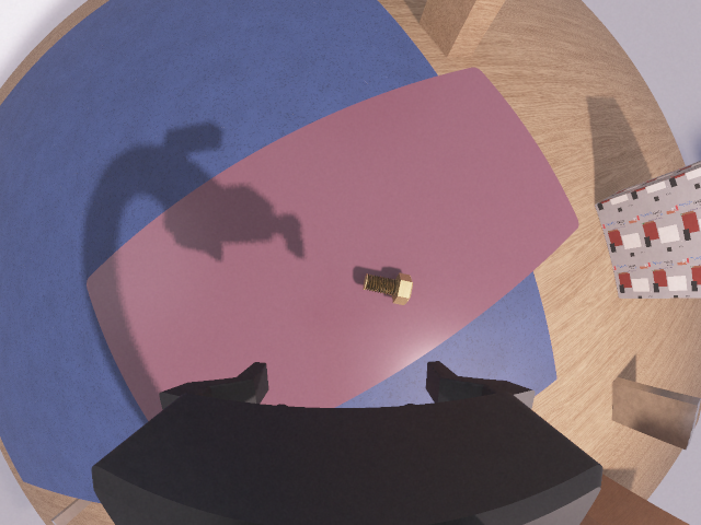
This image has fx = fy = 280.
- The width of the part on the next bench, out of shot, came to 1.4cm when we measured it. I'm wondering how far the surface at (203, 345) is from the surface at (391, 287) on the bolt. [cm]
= 19.8
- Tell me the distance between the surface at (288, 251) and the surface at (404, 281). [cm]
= 11.3
